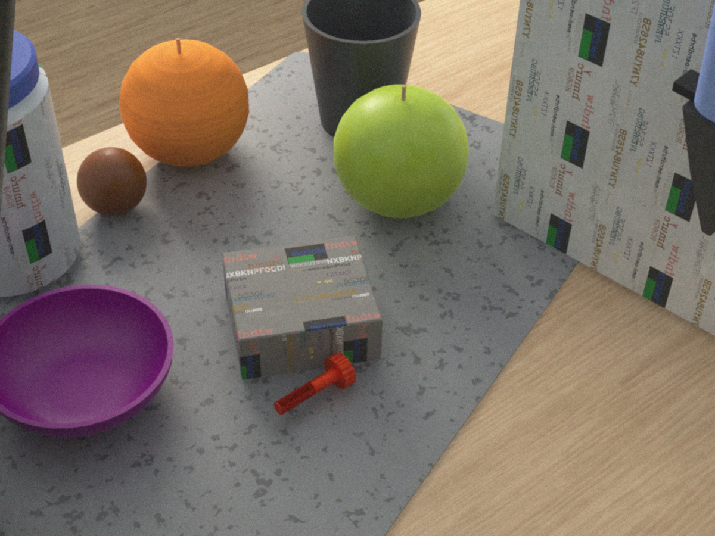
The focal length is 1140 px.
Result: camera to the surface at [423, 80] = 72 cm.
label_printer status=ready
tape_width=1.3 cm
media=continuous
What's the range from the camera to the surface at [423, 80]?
72 cm
